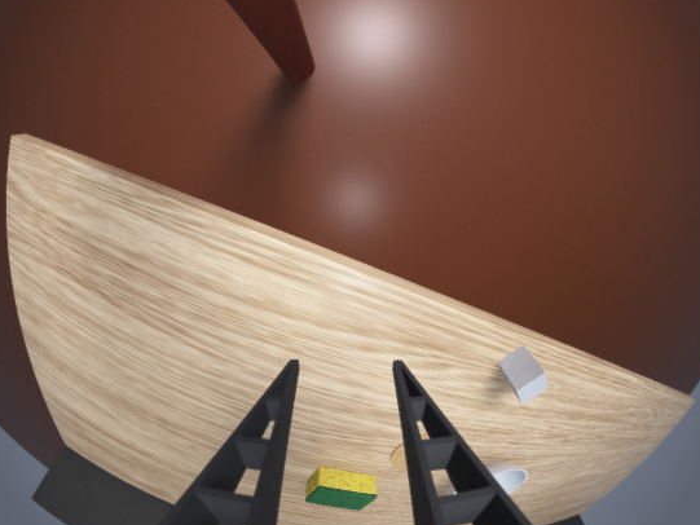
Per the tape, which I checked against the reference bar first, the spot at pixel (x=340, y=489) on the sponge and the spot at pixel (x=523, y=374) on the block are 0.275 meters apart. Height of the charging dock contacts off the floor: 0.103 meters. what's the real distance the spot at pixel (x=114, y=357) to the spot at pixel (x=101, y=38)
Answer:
Straight line: 1.109 meters.
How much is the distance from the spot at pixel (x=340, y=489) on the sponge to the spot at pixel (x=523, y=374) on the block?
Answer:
0.275 meters
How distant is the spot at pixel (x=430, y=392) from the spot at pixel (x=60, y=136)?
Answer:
It comes to 1.39 meters.
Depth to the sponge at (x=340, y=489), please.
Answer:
That's 0.32 meters.
